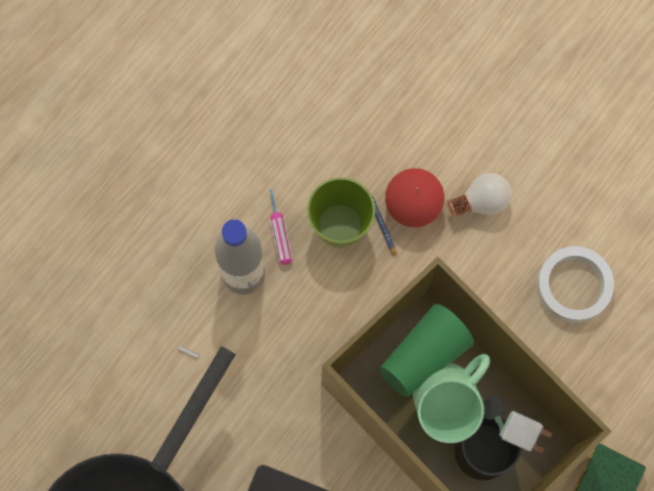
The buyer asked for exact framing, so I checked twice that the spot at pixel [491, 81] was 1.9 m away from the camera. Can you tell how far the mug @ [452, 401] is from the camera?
1.69 m

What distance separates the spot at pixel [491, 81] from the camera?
1.9 m

